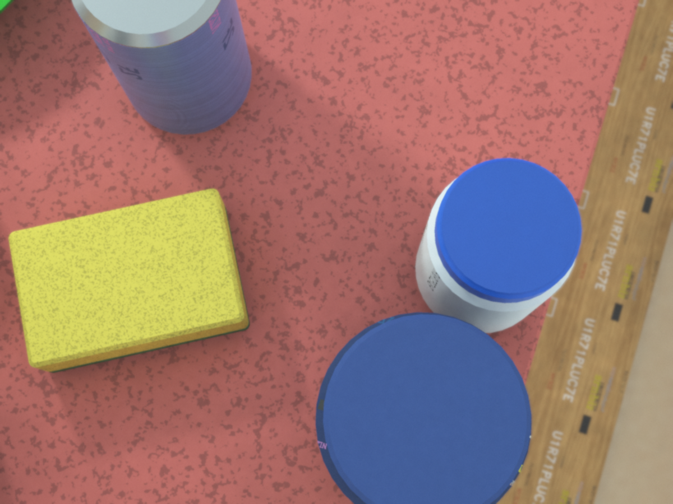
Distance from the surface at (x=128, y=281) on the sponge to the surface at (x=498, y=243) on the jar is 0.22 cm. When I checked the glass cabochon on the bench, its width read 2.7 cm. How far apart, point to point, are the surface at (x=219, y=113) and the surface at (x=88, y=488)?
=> That's roughly 19 cm.
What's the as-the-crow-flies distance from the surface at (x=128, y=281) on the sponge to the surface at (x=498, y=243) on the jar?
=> 0.22 cm can't be right. It looks like about 18 cm.
